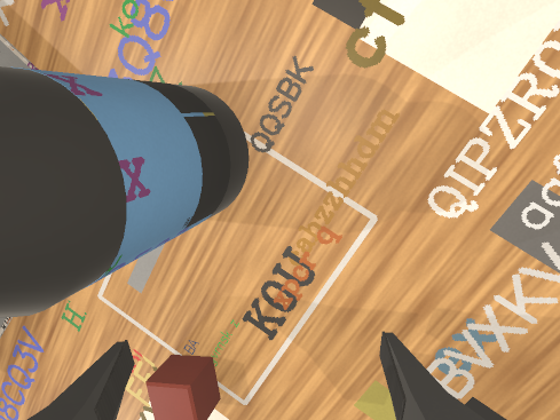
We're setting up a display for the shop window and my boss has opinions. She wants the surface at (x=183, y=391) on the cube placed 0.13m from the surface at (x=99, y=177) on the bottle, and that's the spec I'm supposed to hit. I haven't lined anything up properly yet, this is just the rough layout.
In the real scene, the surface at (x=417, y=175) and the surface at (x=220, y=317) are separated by 0.09m, point to point.
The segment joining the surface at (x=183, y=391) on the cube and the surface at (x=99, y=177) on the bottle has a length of 0.1m.
